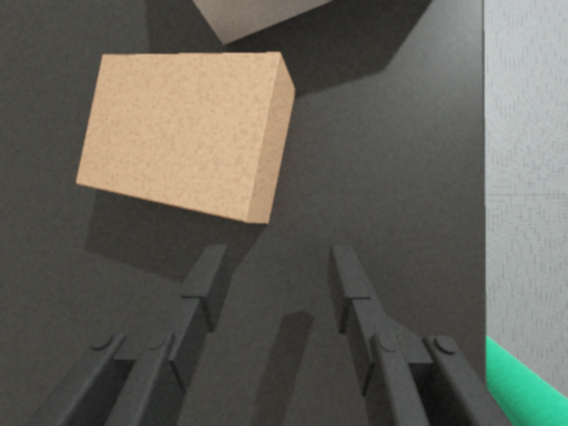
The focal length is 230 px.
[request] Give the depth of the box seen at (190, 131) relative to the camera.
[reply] 124mm
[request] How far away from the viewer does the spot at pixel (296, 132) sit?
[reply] 142mm
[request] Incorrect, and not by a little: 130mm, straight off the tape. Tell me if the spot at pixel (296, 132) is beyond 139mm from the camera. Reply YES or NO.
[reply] NO
